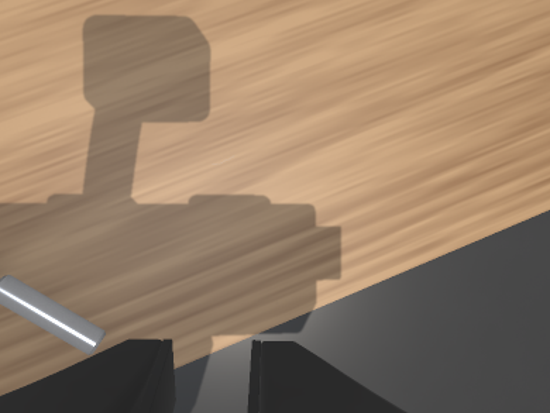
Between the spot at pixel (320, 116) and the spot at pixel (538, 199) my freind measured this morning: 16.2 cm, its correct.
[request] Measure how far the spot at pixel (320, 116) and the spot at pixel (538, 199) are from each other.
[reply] 16.2 cm
